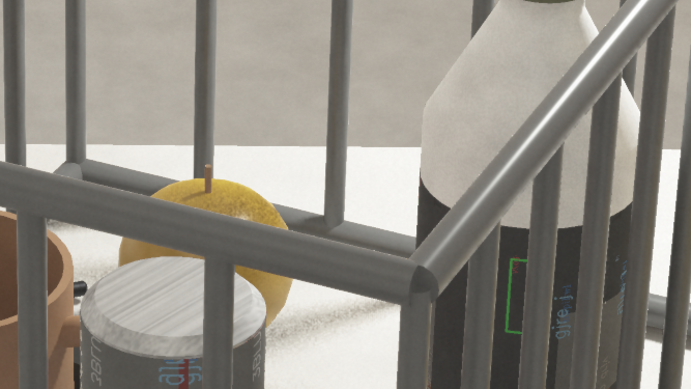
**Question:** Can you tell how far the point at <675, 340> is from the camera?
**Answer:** 43.2 inches

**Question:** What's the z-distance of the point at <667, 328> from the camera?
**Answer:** 43.2 inches

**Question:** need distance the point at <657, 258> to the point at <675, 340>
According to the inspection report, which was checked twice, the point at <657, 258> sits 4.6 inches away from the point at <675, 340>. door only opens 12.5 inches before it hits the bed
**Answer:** 4.6 inches

